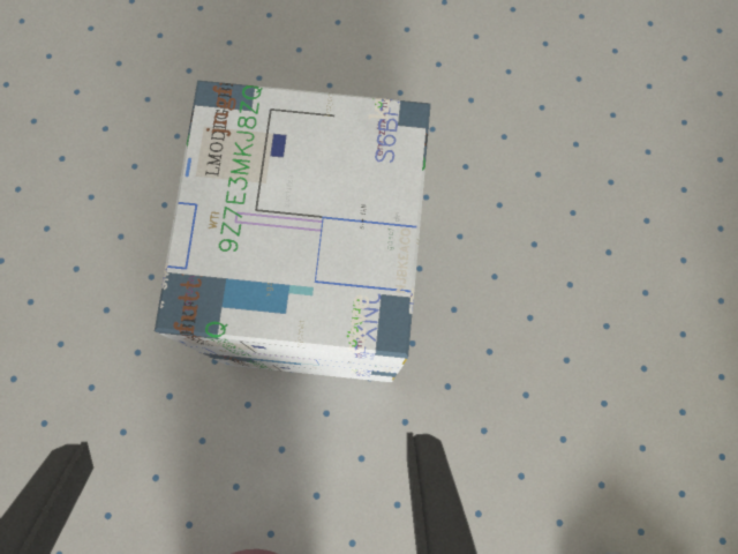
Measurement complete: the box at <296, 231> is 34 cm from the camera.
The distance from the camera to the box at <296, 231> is 34 cm.
